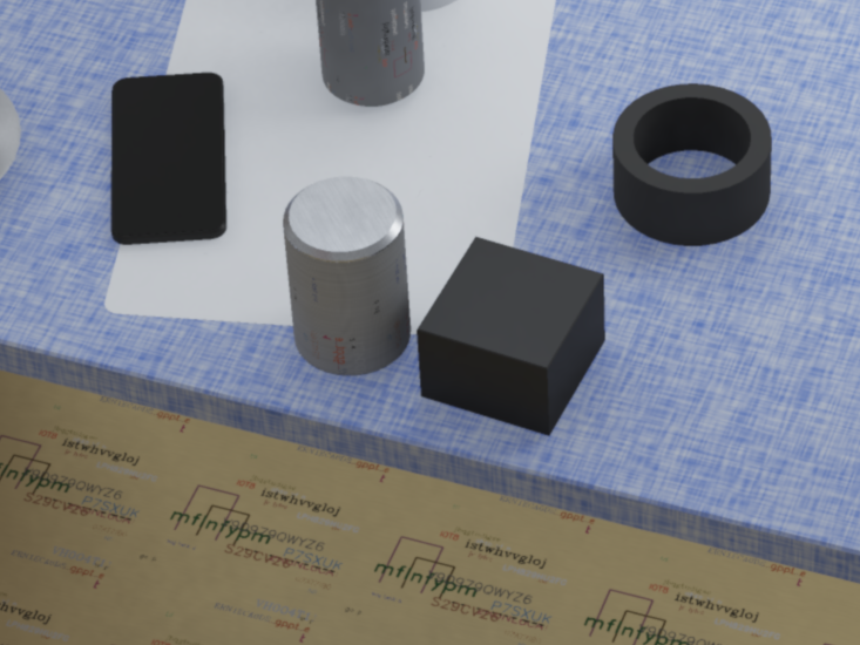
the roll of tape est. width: 10 cm
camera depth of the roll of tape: 260 cm
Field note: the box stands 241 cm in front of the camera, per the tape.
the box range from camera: 241 cm
